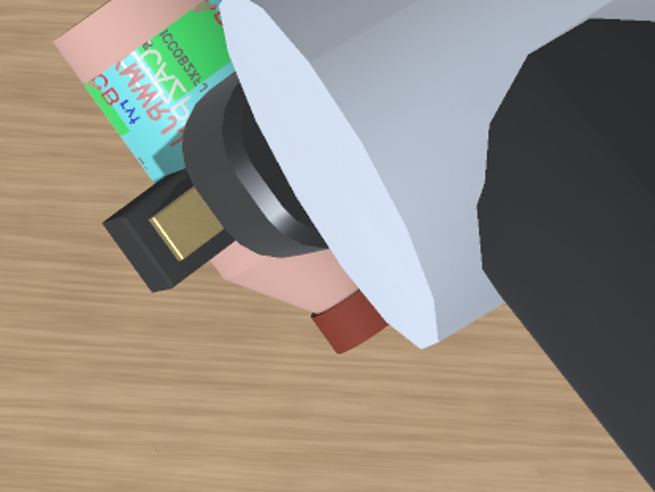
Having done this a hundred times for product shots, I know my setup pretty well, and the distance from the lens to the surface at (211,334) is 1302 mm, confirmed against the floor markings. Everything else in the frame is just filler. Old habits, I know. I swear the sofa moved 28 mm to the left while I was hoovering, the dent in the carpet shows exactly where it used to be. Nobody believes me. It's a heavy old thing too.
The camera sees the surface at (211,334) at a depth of 1302 mm.
